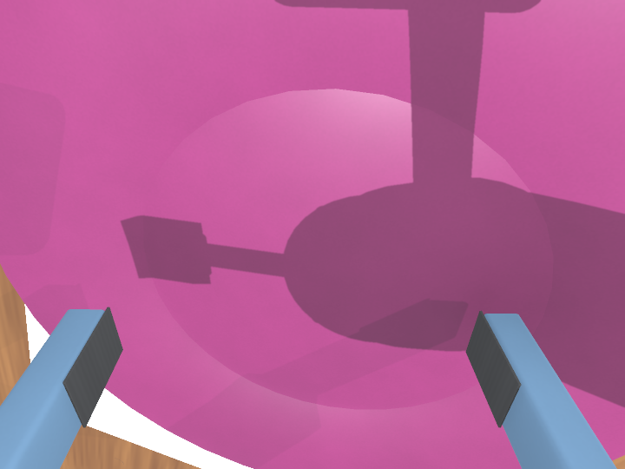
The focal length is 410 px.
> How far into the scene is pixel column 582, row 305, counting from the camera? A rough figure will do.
12 centimeters.
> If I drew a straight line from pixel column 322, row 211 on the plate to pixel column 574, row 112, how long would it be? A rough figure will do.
7 centimeters.
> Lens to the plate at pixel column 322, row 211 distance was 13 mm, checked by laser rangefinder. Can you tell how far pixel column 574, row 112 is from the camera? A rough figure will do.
9 centimeters.
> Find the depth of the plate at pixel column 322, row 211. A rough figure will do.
13 mm can't be right. It looks like about 13 centimeters.
